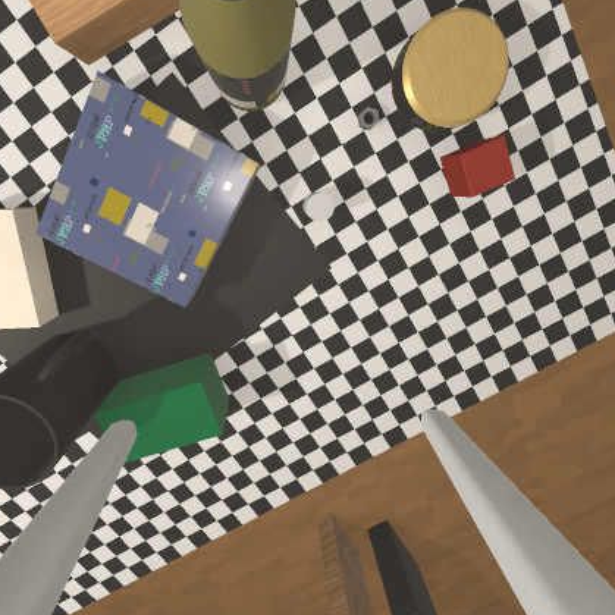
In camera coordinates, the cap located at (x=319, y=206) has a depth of 0.3 meters.
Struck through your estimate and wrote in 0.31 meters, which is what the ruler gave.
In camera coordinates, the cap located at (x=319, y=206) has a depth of 0.31 meters.
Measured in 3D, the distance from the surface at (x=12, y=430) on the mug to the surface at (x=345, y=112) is 0.43 meters.
